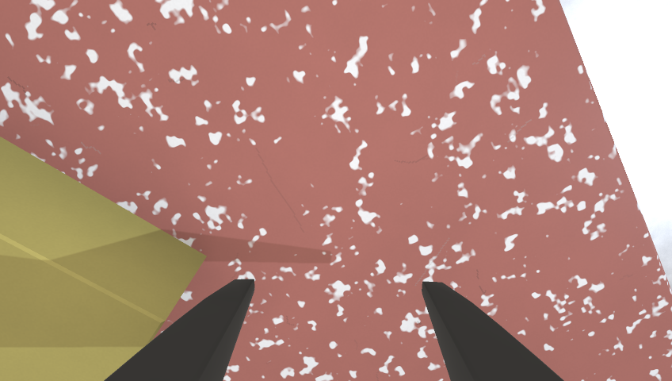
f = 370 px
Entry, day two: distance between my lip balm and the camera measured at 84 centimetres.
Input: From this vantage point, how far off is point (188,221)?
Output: about 15.2 centimetres
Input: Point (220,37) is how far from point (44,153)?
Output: about 8.1 centimetres
